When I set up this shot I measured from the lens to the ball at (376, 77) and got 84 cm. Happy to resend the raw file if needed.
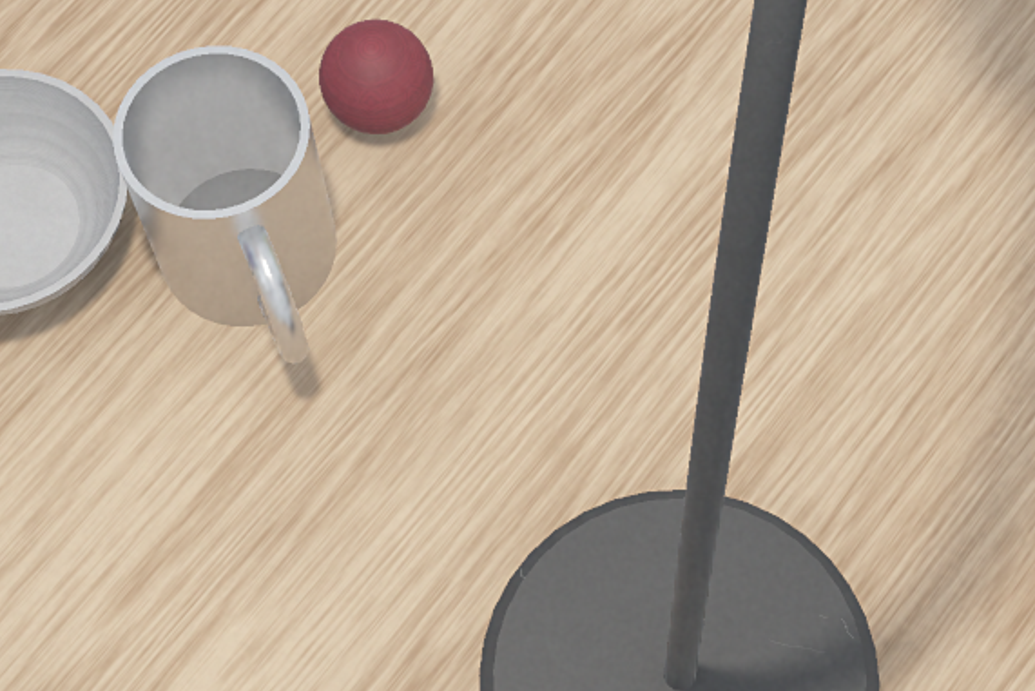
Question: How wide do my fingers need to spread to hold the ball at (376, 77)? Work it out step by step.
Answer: Depth ~ 84.0 cm (as stated)
Endpoints: (319, 77), (432, 77)
Span in pixels = 432 - 319 = 113 px
Focal length ~ 2290 px
True span = depth * span in pixels / focal length = 84.0 * 113 / 2290 = 4.1 cm
